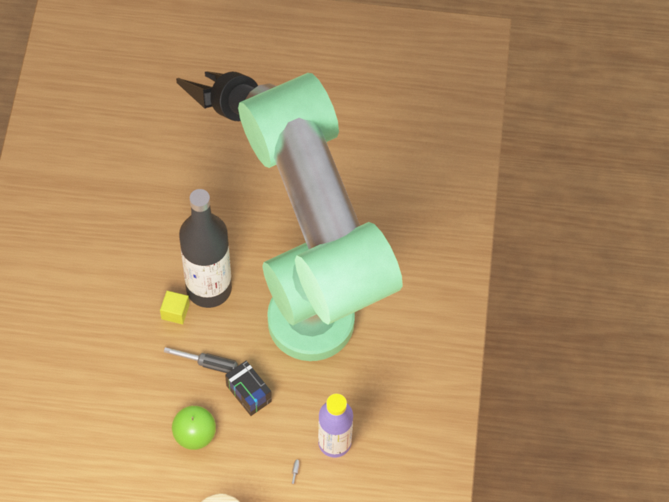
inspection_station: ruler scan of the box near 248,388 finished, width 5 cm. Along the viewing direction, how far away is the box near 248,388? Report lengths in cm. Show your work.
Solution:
Physical size ≈ 5.0 cm, as given
Endpoints: (236, 398), (260, 378)
Apparent size = √((260 − 236)² + (398 − 378)²) = 31 px
Focal length ≈ 1760 px
Distance = focal length × physical size ÷ apparent size = 1760 × 5.0 ÷ 31 = 283.9 cm
